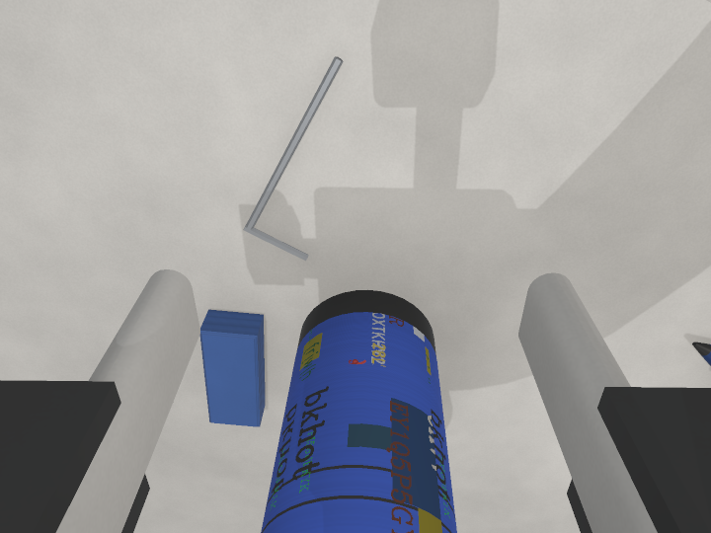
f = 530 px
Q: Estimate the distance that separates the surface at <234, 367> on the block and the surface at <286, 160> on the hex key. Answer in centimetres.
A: 9.6cm
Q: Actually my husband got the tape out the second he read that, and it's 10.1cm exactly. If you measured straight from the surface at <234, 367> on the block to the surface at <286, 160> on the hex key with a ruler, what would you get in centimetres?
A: 10.1cm
